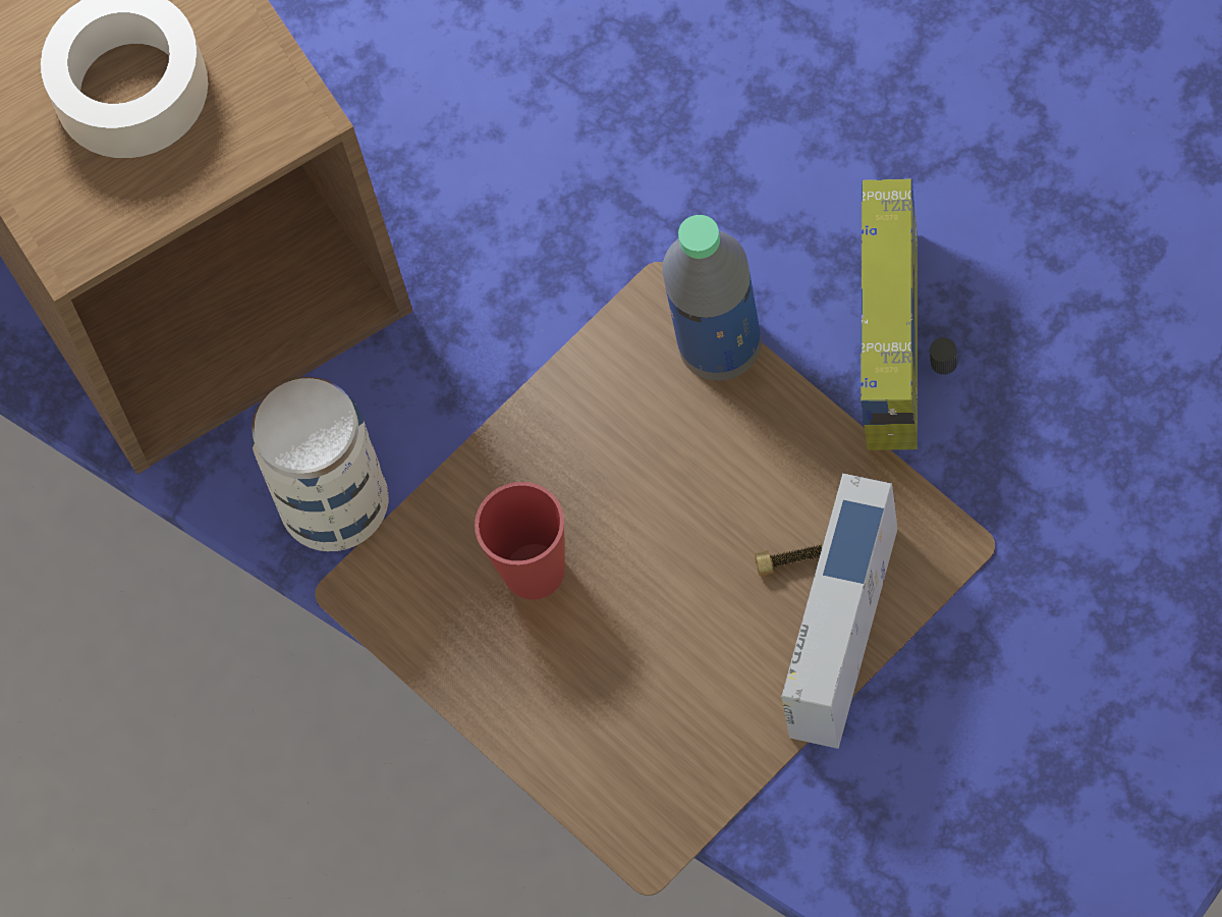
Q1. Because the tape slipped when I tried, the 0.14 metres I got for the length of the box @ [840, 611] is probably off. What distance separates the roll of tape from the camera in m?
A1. 3.52

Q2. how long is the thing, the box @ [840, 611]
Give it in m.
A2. 0.2

